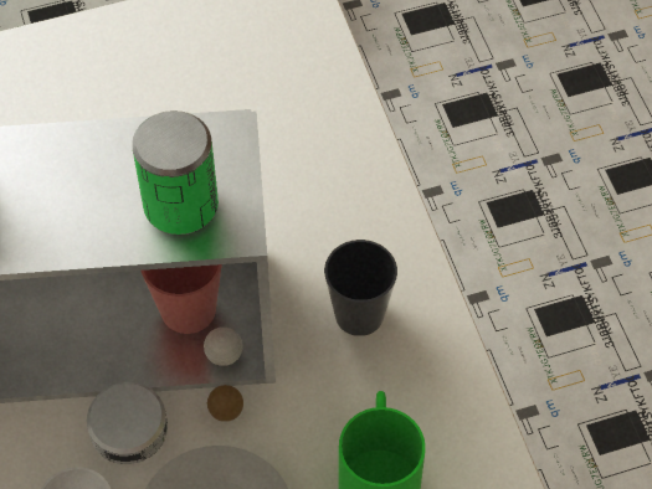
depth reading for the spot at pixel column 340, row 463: 1.61 meters.
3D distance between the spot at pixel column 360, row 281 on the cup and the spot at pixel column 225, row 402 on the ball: 0.22 meters.
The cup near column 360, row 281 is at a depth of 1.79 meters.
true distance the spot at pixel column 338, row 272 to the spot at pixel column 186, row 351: 0.19 meters.
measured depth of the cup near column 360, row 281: 1.79 meters.
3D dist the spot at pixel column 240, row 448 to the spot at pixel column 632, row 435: 1.21 meters.
